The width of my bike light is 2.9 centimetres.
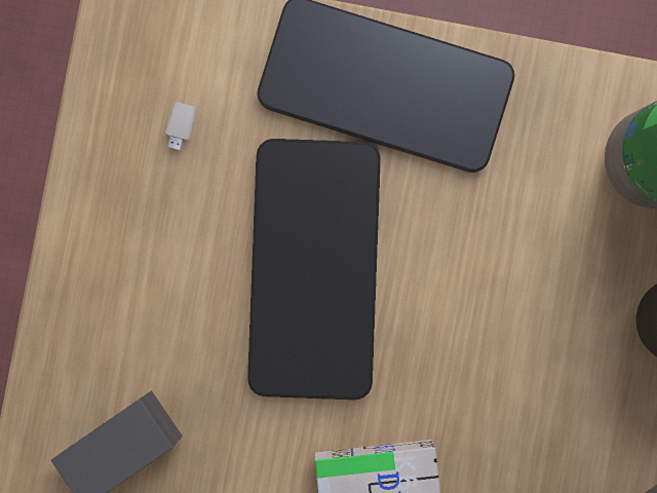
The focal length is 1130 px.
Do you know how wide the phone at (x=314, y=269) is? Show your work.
Depth ≈ 65.9 cm
Edge pixels: (251, 266), (375, 271)
Apparent span = √((375 − 251)² + (271 − 266)²) = 124 px
Real span = depth × apparent span ÷ focal length = 65.9 × 124 ÷ 1130 = 7.2 cm
